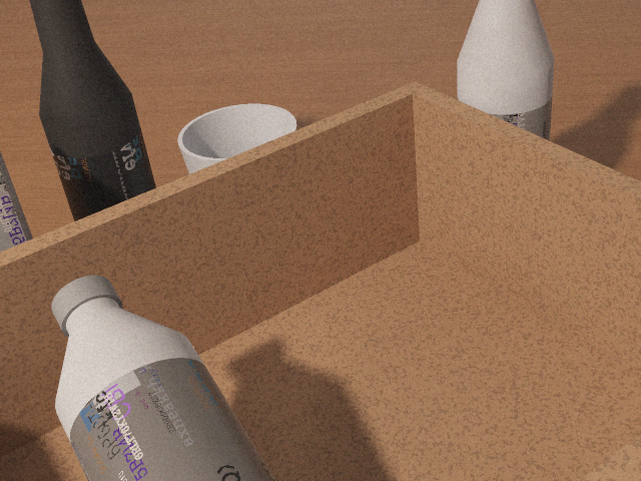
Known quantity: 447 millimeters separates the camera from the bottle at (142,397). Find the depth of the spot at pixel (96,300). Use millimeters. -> The depth is 519 millimeters.
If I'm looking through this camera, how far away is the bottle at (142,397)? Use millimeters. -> The stated value is 447 millimeters.
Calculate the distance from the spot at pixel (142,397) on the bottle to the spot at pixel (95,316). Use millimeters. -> Straight line: 80 millimeters.
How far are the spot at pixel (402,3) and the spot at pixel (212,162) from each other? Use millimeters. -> I get 790 millimeters.
